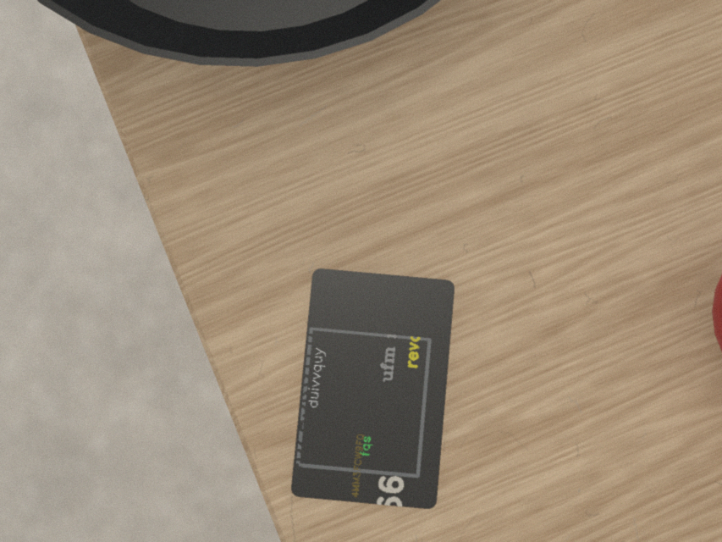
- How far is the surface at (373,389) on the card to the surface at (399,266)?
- 4.8 cm
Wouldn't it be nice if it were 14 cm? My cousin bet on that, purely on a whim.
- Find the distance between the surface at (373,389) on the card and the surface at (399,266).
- 4.8 cm
